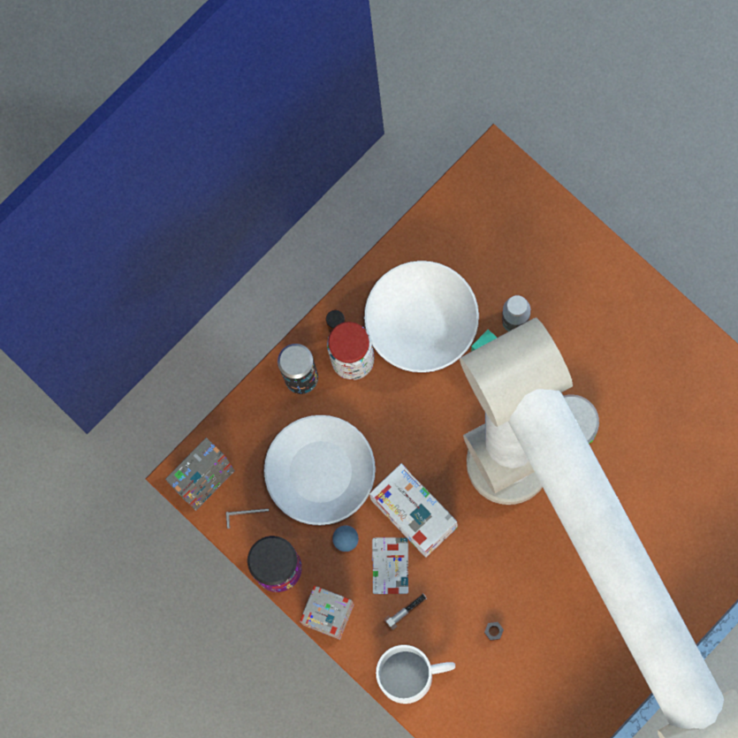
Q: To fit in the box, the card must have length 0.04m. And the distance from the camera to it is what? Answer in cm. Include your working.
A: Physical size ≈ 8.4 cm
Opposite edges: (390, 538), (390, 593)
Size in pixels = 593 - 538 = 55 px
Focal length ≈ 2150 px
Distance = focal length · physical size / size in pixels = 2150 · 8.4 / 55 = 328.4 cm
